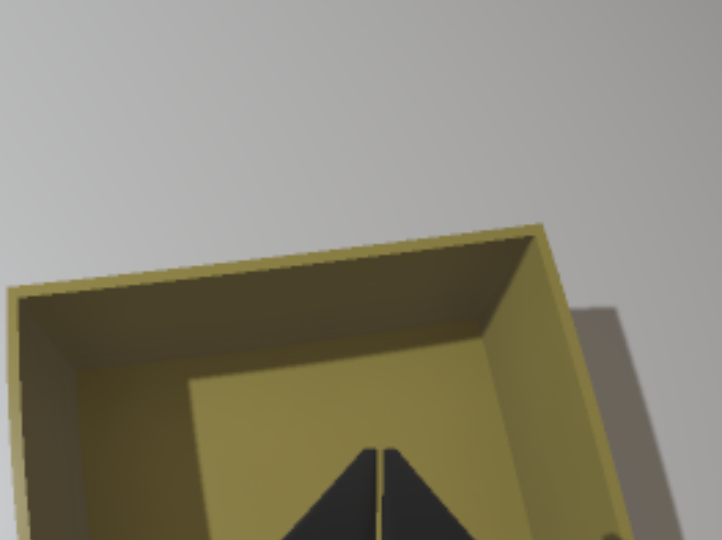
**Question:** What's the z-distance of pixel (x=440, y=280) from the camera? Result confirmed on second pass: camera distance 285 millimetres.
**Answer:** 285 millimetres

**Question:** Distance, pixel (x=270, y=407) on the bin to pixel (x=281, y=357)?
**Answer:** 22 millimetres

